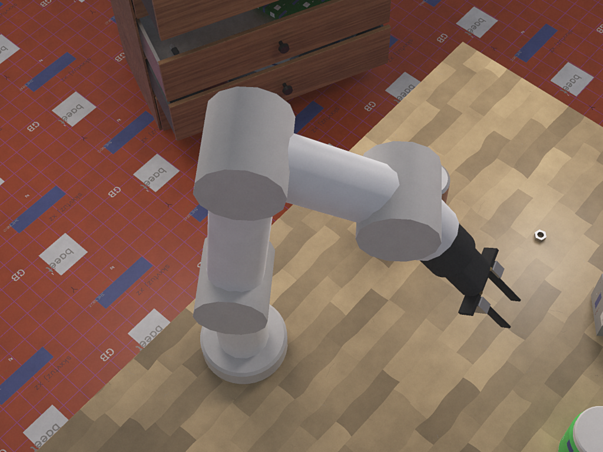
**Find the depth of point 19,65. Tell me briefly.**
I'd say 283.5 cm.

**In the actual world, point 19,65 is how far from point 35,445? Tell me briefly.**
Somewhere around 116.2 cm.

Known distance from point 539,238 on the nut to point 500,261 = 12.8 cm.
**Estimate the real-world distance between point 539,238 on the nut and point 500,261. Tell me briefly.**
I get 12.8 cm.

